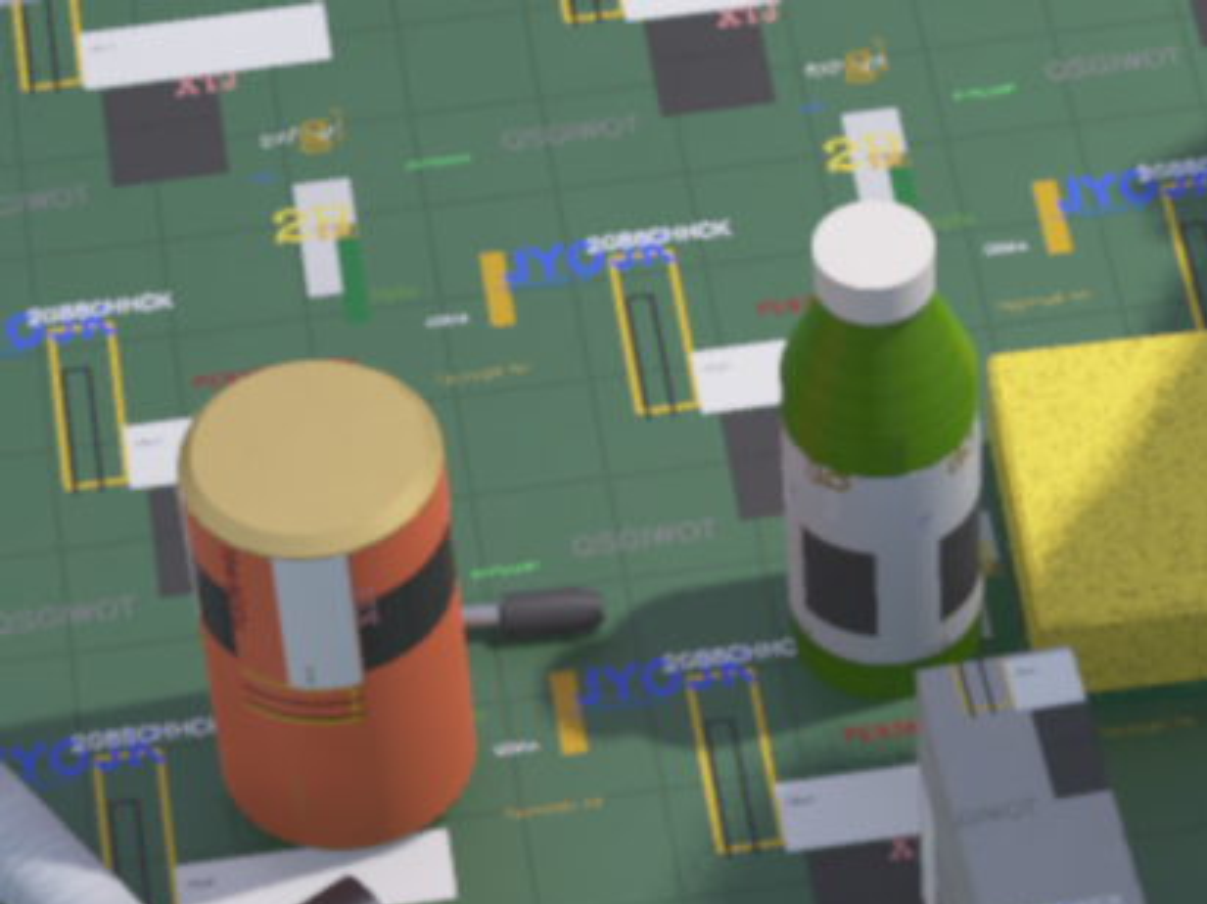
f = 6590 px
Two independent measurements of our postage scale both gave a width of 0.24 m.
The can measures 0.06 m across.
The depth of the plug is 1.74 m.
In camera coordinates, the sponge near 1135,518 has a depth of 1.72 m.
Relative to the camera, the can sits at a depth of 1.62 m.
